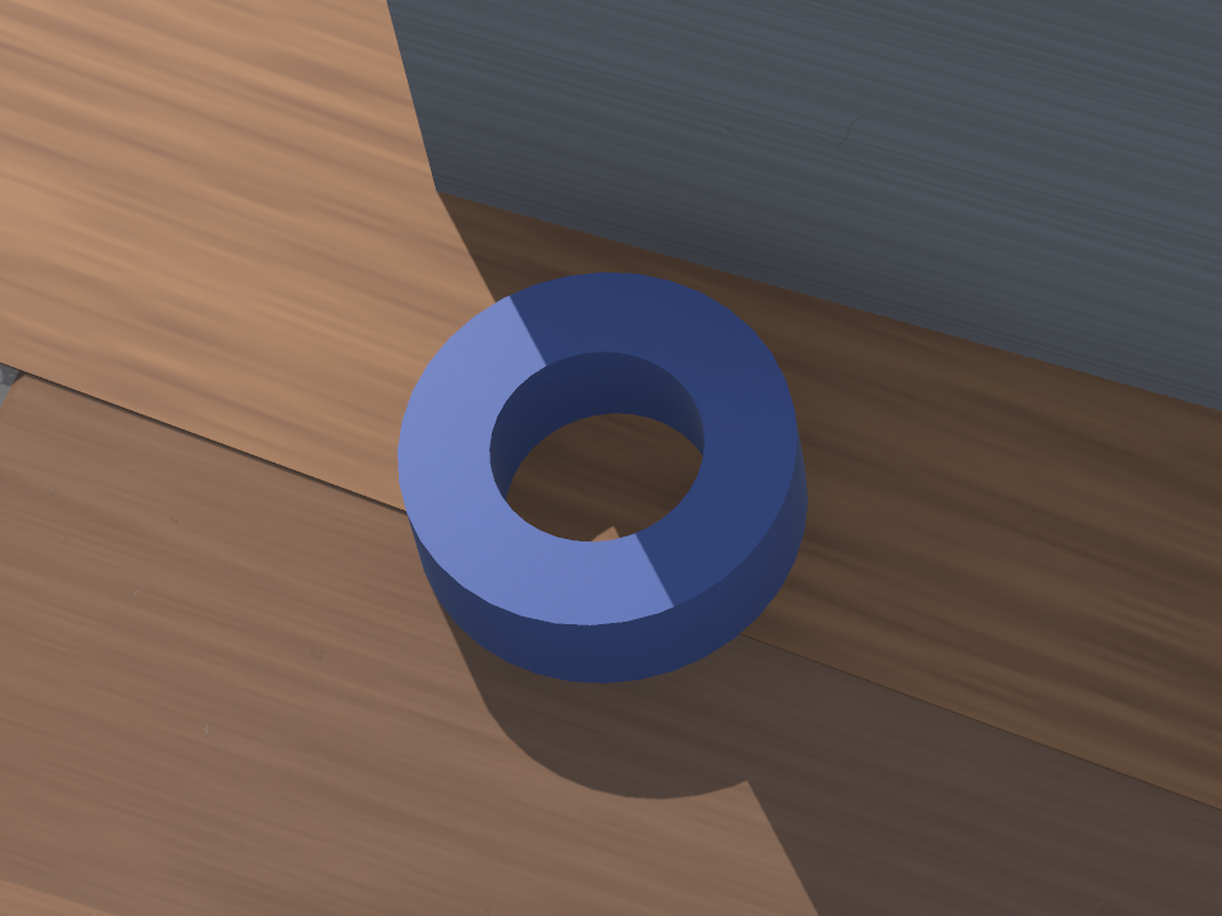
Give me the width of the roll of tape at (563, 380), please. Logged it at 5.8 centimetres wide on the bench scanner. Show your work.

True span ≈ 5.8 cm (from the question)
No estimate is needed, so the answer is 5.8 cm.
